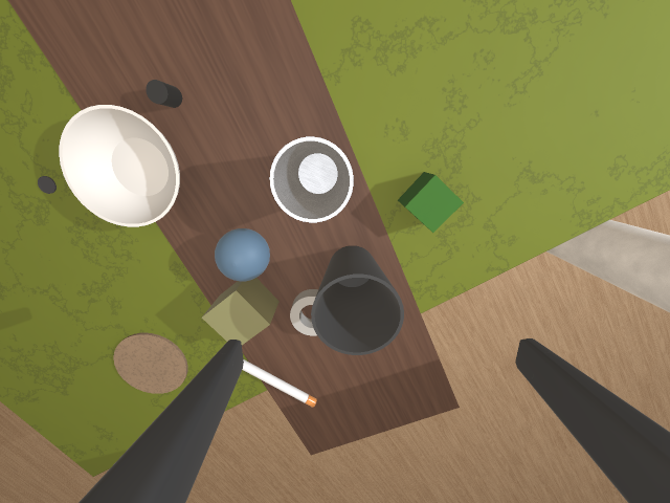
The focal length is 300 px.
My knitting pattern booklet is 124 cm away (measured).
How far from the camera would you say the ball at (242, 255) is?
about 29 cm

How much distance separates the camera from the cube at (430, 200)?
about 29 cm

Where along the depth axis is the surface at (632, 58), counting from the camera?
about 28 cm

